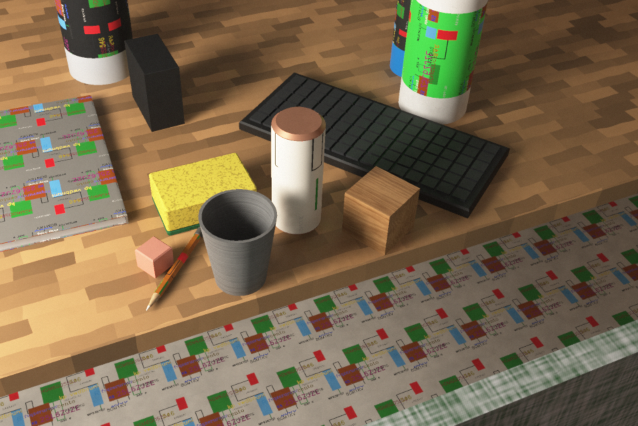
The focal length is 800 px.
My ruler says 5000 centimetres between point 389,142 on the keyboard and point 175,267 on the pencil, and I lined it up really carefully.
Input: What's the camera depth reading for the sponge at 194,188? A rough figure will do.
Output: Around 85 centimetres.
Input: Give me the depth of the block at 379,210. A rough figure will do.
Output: I'd estimate 81 centimetres.
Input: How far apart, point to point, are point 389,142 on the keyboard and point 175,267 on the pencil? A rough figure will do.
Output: Roughly 30 centimetres. The 5000 centimetres figure must have the wrong number or unit.
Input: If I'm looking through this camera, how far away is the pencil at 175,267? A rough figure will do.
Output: 80 centimetres, roughly.
